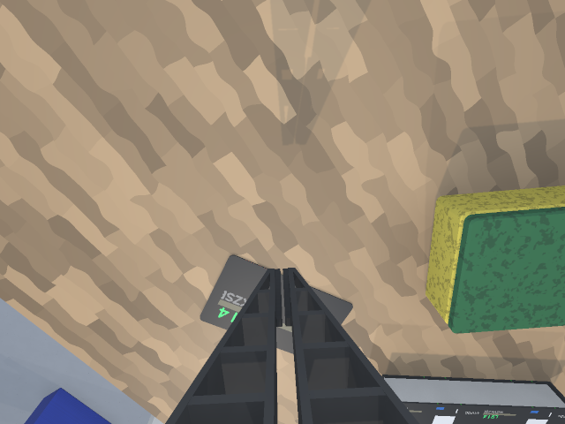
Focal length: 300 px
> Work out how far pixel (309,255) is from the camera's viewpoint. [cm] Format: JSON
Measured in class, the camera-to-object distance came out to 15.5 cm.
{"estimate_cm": 15.5}
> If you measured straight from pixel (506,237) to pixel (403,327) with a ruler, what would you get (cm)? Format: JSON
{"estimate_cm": 8.1}
